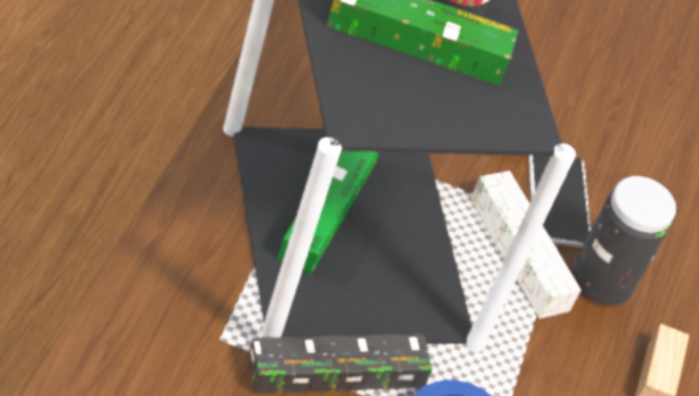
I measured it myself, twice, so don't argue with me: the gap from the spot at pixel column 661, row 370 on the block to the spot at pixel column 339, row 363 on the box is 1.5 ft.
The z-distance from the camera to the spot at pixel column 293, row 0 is 9 ft.
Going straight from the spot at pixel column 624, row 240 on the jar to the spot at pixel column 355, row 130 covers 1.7 ft.
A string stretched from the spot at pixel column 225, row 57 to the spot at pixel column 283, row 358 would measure 6 ft.
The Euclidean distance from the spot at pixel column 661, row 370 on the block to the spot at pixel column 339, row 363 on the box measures 1.5 ft.
